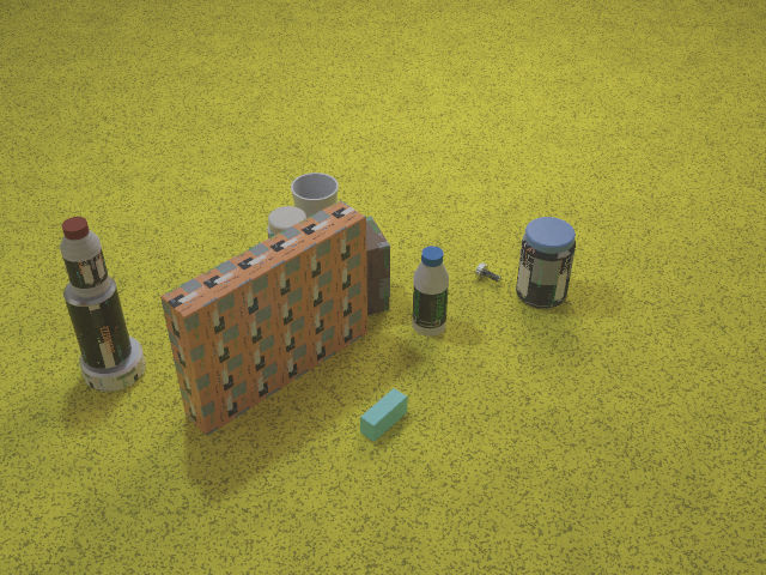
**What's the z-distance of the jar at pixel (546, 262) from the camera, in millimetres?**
1319 mm

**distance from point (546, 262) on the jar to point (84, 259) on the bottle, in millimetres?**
630 mm

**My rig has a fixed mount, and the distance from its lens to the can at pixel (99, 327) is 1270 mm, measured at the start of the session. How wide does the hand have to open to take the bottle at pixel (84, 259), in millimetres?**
49 mm

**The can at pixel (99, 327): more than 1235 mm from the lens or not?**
yes

